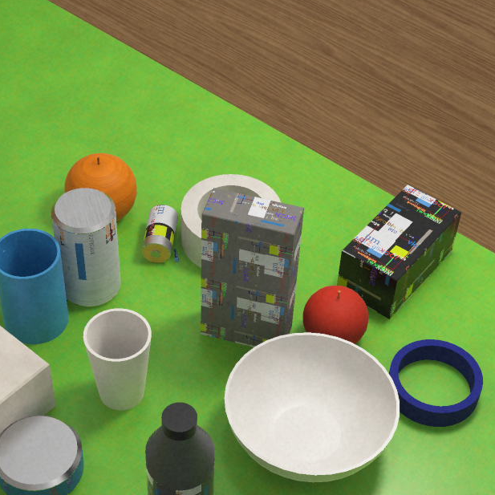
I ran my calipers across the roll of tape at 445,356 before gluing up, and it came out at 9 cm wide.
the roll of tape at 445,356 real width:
9 cm.
